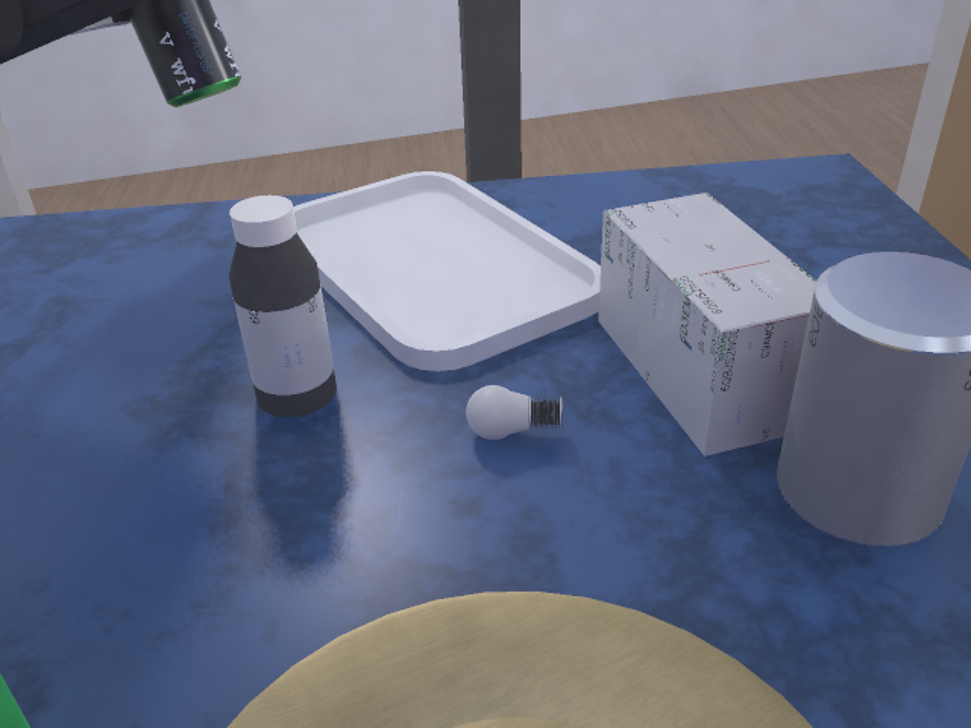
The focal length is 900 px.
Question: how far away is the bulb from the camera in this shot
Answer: 0.447 m

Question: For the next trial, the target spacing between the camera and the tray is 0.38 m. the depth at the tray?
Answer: 0.603 m

